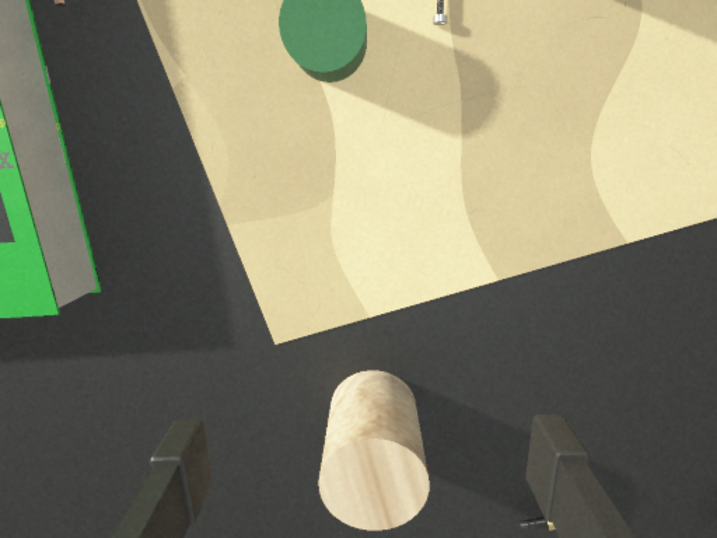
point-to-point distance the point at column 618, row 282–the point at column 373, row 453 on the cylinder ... 137 mm.
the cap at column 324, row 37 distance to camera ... 153 mm.
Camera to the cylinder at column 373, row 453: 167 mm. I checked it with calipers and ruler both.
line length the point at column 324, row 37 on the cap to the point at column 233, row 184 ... 74 mm.
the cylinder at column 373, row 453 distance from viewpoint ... 167 mm.
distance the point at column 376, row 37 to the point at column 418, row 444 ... 167 mm.
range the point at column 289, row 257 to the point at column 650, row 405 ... 195 mm.
